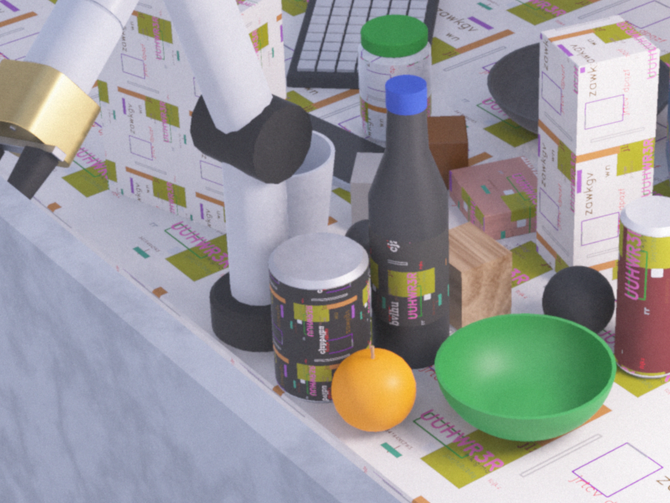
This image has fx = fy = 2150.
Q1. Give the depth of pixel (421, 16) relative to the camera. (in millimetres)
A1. 2116

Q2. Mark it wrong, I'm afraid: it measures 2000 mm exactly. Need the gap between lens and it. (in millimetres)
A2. 2000

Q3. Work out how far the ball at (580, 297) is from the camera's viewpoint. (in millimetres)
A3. 1548

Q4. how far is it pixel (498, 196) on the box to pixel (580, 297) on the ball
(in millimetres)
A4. 183

